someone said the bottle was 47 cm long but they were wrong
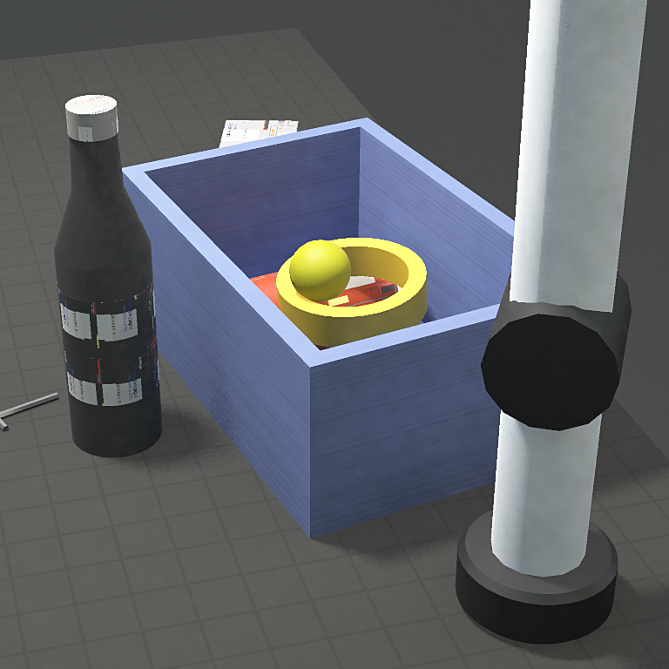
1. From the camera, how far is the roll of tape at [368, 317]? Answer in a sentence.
The z-distance from the camera to the roll of tape at [368, 317] is 94.3 cm.
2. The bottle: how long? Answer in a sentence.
The span of the bottle along its longest direction is 23.5 cm.
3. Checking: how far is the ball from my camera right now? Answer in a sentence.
The distance between the lens and the ball is 94.8 cm.
